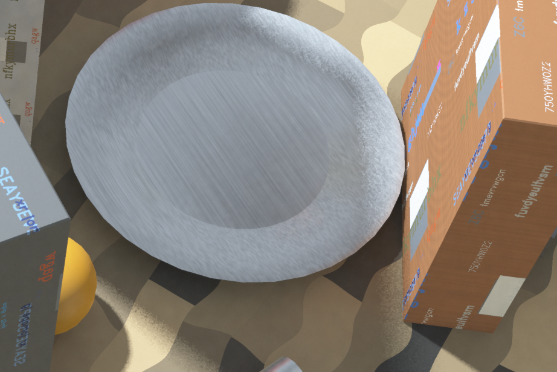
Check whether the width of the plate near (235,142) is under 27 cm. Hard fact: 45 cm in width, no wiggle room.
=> no
